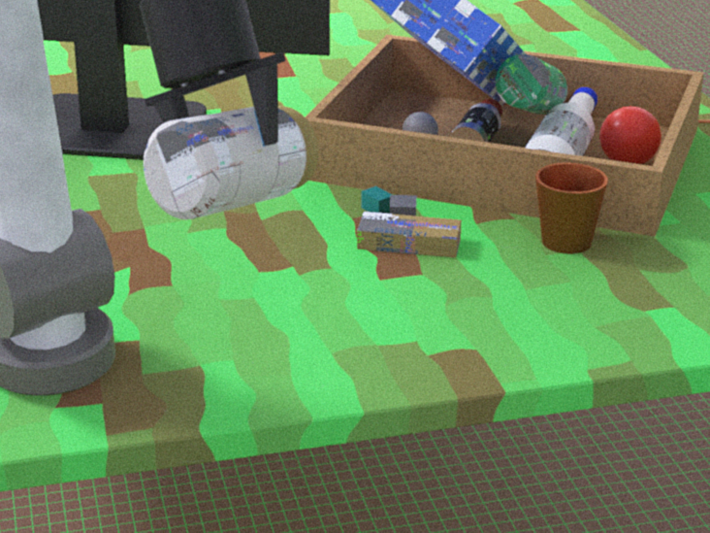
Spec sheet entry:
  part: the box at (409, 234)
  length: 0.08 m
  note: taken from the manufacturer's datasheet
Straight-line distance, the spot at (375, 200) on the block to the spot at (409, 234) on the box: 0.07 m.
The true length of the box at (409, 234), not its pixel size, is 0.08 m.
